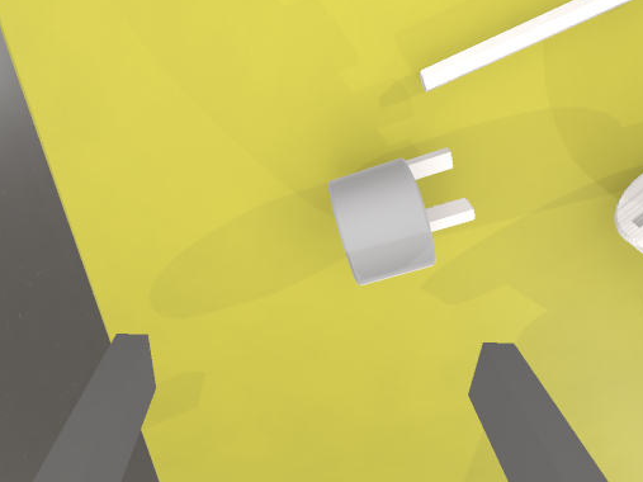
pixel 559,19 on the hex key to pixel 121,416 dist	6.7 inches
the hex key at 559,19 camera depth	5.6 inches
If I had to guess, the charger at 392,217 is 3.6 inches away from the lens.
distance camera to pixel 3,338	48.5 inches
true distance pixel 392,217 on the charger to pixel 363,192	0.5 inches
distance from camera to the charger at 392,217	5.6 inches
